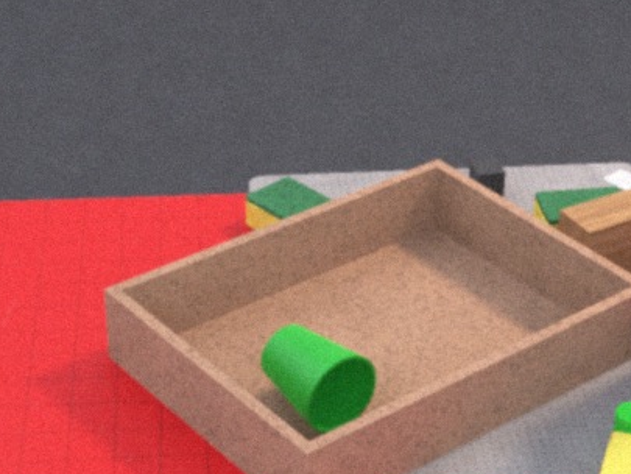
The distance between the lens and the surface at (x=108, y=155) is 3.8 m.
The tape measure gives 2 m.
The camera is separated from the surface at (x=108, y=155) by 2 m.
